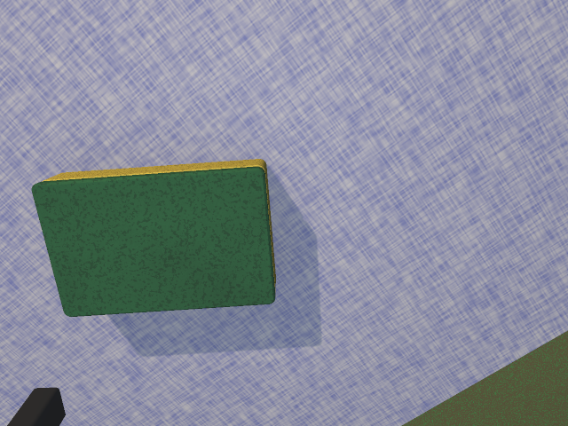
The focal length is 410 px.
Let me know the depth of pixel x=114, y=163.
It's 8.3 inches away.
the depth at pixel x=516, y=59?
Somewhere near 7.7 inches.
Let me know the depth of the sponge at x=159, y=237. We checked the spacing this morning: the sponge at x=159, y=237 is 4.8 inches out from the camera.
That's given as 4.8 inches.
